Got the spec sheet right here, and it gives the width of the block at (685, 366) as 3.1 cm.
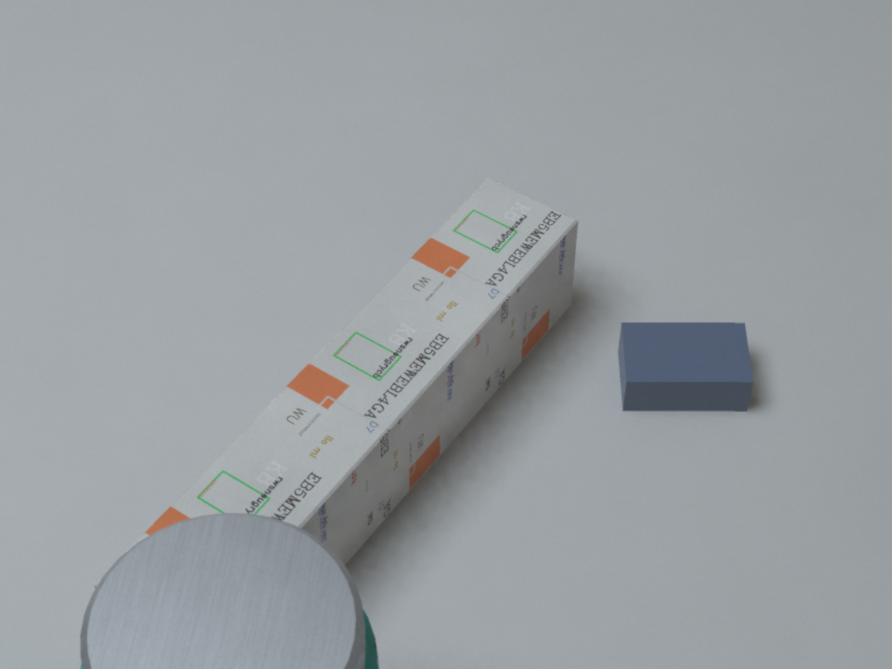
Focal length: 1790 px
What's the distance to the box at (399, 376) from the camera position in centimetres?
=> Approx. 57.1 cm.
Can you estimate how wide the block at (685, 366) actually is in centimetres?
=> 3.1 cm.
